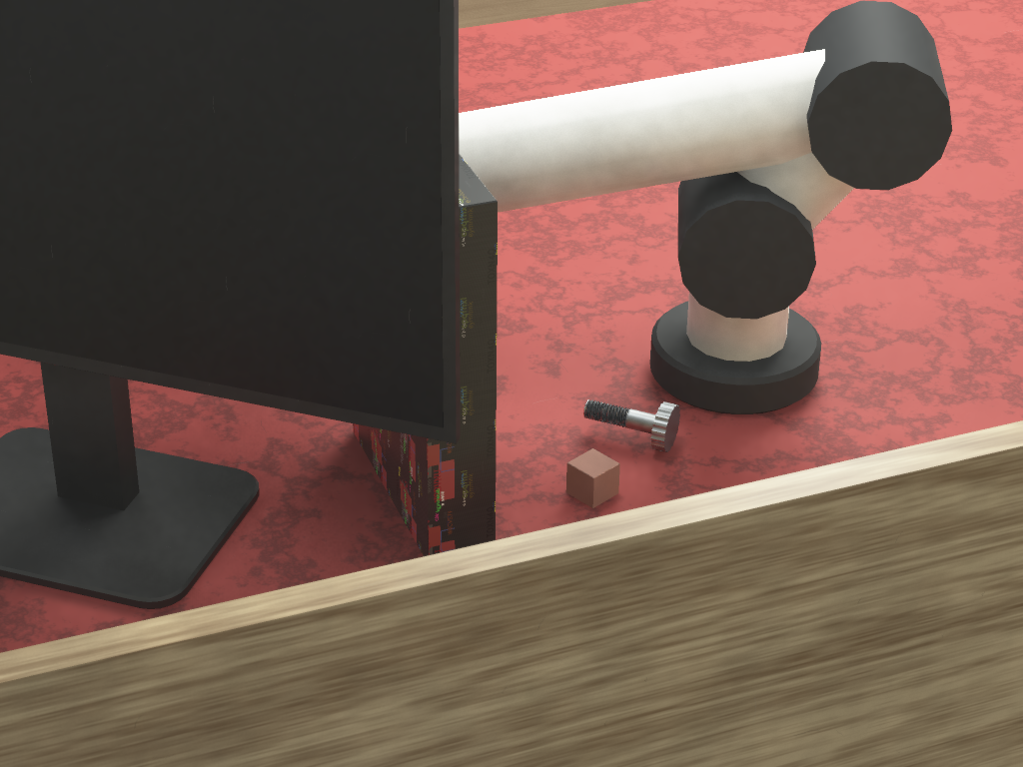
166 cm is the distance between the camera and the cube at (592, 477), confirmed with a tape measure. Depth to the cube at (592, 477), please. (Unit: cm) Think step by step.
Depth ≈ 166.0 cm (as stated)
No estimate is needed, so the answer is 166.0 cm.
